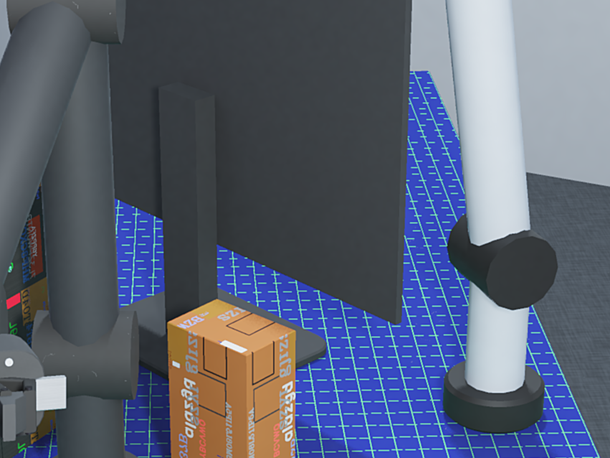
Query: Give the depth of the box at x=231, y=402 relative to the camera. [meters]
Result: 1.43 m
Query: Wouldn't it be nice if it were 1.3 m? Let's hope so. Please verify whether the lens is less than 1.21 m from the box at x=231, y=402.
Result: No
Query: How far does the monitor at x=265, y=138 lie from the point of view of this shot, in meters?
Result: 1.61 m
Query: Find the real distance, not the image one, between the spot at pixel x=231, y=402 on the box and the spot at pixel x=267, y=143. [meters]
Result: 0.29 m
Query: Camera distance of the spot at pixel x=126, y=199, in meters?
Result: 1.8 m
